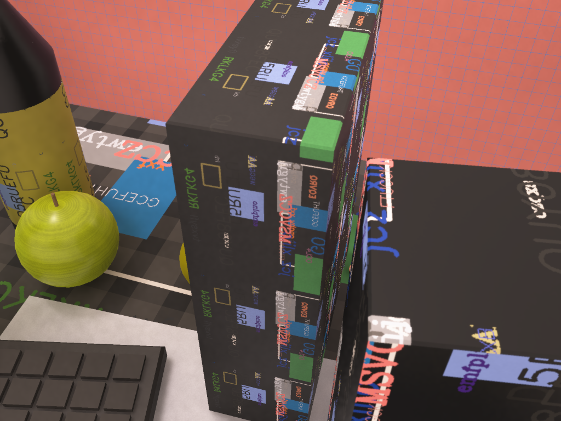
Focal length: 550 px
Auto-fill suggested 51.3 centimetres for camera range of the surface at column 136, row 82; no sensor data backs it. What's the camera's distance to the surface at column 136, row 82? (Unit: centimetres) Approx. 75.4 centimetres
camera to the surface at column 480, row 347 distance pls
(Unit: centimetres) Approx. 12.9 centimetres
